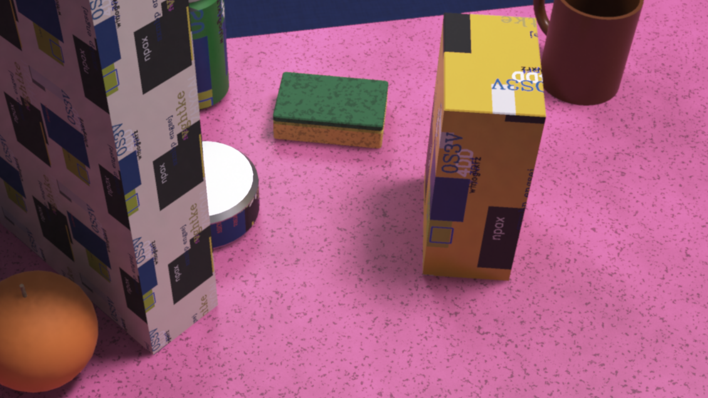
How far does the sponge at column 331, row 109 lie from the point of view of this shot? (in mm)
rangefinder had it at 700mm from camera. 700
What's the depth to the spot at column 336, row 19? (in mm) 1824
